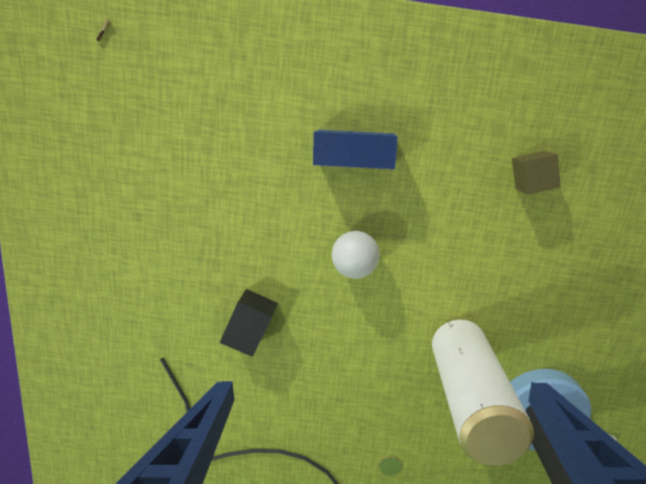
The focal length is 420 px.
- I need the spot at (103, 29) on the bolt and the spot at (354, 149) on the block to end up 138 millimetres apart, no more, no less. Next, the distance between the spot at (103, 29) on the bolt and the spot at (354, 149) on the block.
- Approximately 227 millimetres.
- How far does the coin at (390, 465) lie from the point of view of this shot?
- Approximately 471 millimetres.
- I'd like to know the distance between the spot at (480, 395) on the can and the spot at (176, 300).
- Approximately 298 millimetres.
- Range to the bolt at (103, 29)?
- Approximately 355 millimetres.
